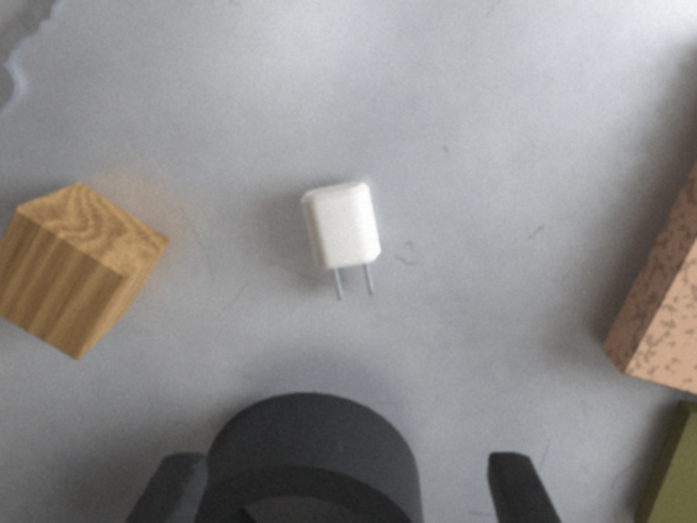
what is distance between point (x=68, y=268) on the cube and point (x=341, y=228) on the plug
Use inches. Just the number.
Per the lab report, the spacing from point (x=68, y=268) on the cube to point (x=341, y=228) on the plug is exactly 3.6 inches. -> 3.6
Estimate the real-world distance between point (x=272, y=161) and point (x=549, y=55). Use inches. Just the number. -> 4.1
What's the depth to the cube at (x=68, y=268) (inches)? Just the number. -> 7
